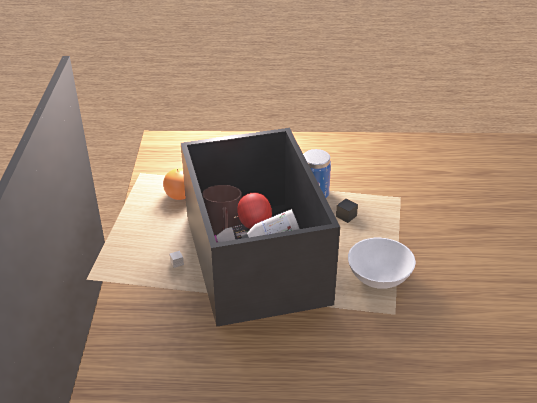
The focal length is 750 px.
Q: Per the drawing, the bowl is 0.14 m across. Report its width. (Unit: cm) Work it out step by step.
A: Physical size ≈ 14.0 cm, as given
So the width is 14.0 cm.
